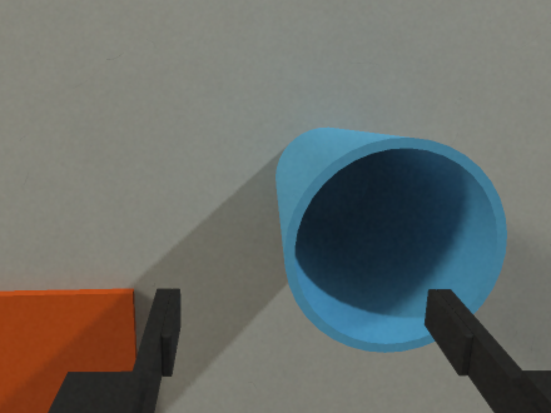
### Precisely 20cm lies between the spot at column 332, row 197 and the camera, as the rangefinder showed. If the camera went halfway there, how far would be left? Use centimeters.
10cm.

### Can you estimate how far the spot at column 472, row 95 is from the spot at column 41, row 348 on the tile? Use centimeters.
18cm.

